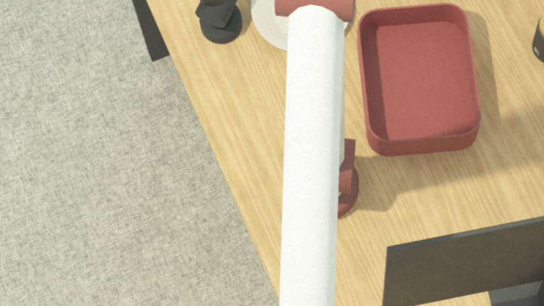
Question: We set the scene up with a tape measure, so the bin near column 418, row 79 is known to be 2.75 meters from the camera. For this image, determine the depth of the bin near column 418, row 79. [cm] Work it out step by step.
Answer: Depth ≈ 275.0 cm (from the question)
No estimate is needed, so the answer is 275.0 cm.
